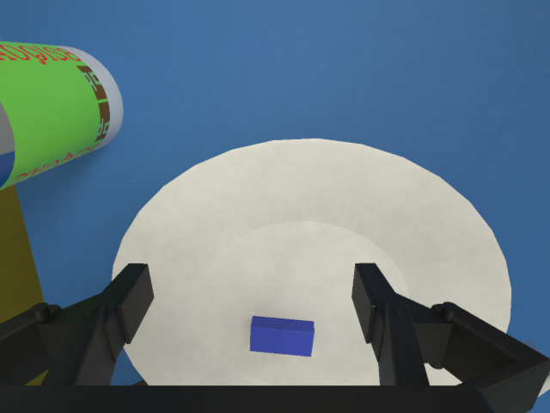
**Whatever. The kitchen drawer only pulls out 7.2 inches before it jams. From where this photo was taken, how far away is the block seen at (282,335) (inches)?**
roughly 9.2 inches

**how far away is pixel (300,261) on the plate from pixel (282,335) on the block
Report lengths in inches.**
roughly 2.3 inches

